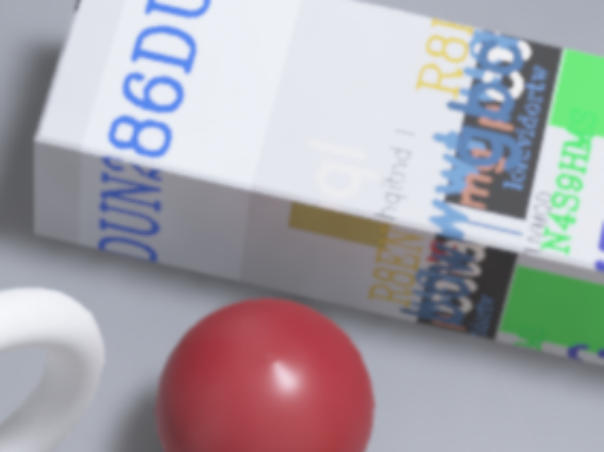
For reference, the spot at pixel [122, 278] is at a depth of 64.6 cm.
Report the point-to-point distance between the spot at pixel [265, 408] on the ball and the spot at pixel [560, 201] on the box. About 7 cm
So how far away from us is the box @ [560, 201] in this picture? About 61.9 cm
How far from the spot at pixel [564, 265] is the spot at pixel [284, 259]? About 5.5 cm
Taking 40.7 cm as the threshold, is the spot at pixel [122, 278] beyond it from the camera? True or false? True
